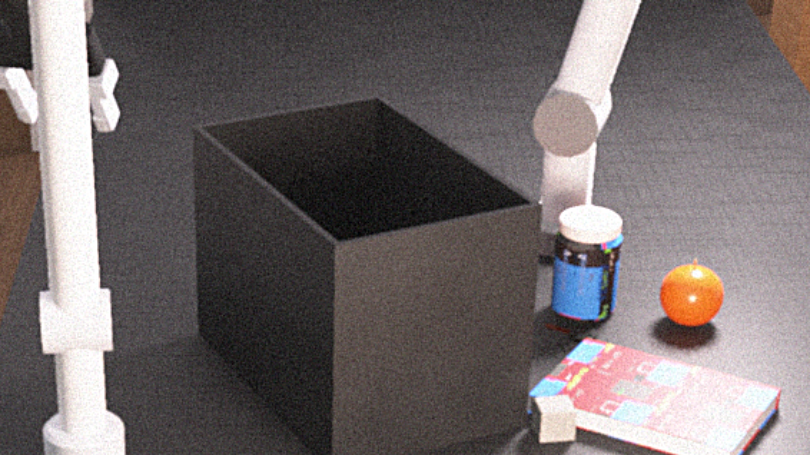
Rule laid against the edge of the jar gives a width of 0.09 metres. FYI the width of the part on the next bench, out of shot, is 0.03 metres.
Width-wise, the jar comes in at 0.09 metres.
